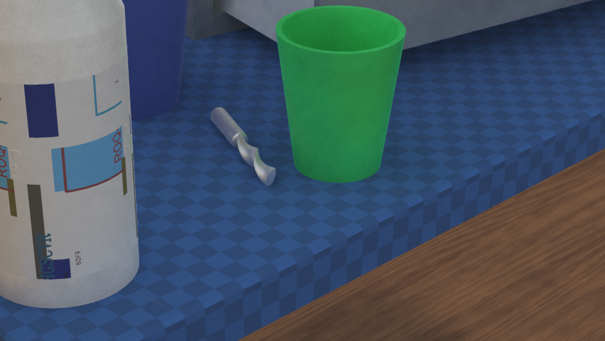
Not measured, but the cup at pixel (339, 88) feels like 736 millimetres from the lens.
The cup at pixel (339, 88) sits 635 millimetres from the camera.
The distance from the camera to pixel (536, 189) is 2018 millimetres.
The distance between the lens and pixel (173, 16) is 711 millimetres.
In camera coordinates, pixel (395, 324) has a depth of 1690 millimetres.
